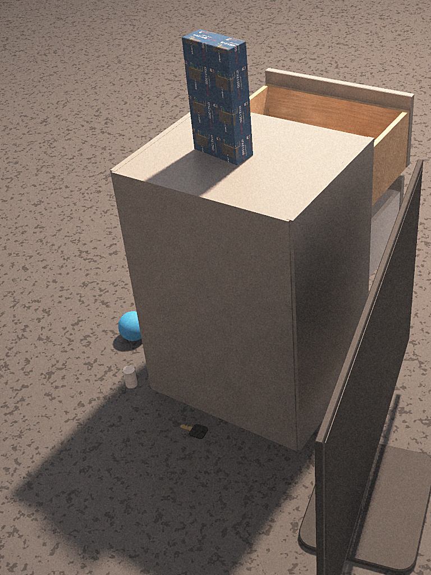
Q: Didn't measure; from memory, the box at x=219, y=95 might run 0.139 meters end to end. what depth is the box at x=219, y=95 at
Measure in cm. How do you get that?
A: Real span ≈ 17.8 cm
Endpoints: (213, 33), (221, 159)
Span in pixels = √((221 - 213)² + (159 - 33)²) = 126 px
Focal length ≈ 820 px
Depth = focal length · real span / span in pixels = 820 · 17.8 / 126 = 115.8 cm
